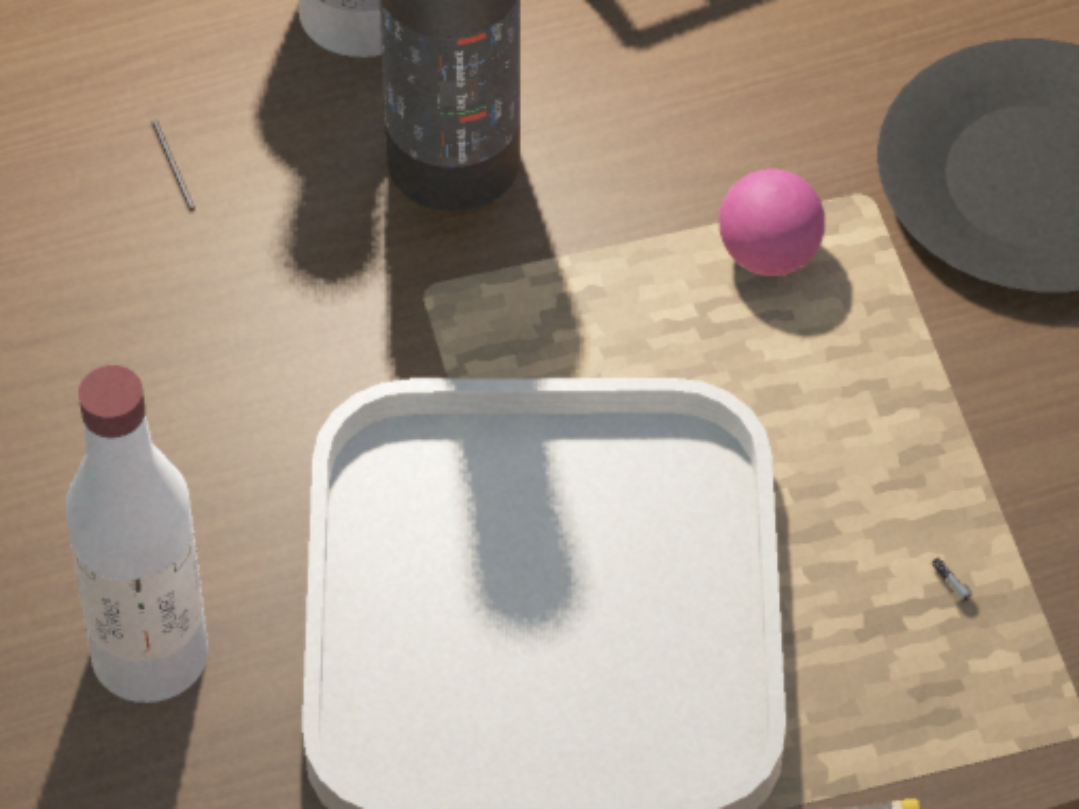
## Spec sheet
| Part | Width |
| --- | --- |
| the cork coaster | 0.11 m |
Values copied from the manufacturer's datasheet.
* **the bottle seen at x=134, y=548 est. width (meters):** 0.06
